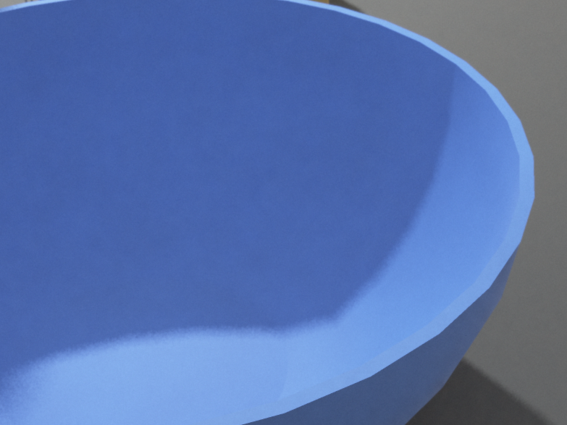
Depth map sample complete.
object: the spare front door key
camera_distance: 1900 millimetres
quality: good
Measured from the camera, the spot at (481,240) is 242 millimetres away.
